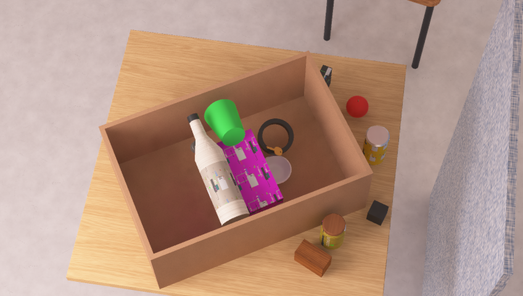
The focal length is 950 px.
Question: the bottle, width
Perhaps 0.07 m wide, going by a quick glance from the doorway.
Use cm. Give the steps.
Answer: Distance from the camera ≈ 240.6 cm
Opposite edges: (200, 173), (227, 162)
Apparent size = √((227 − 200)² + (173 − 162)²) = 29 px
True size = distance from the camera × apparent size ÷ focal length = 240.6 × 29 ÷ 950 = 7.3 cm
